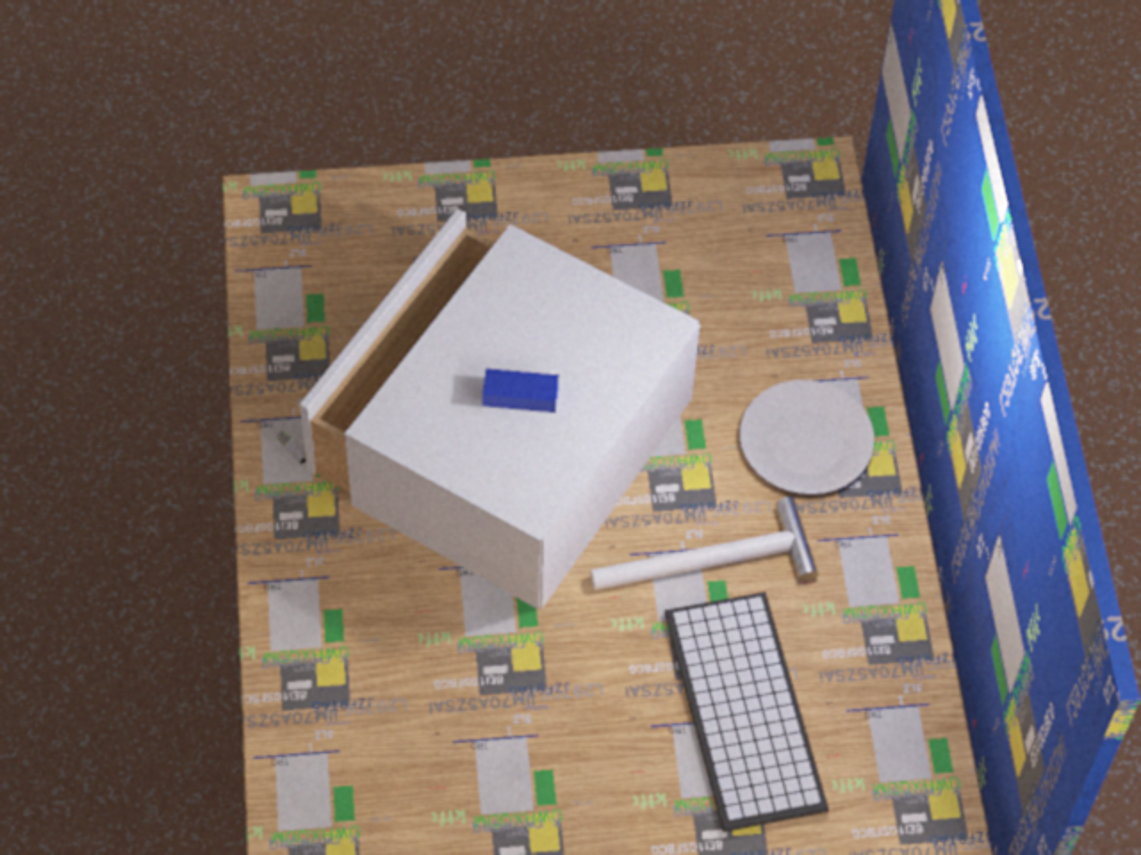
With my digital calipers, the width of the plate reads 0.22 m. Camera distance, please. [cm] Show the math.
Real span = 22.0 cm (from the question)
Endpoints: (740, 436), (872, 436)
Span in the image = 872 - 740 = 132 px
Focal length ≈ 2690 px
Distance = focal length * real span / span in the image = 2690 * 22.0 / 132 = 448.3 cm
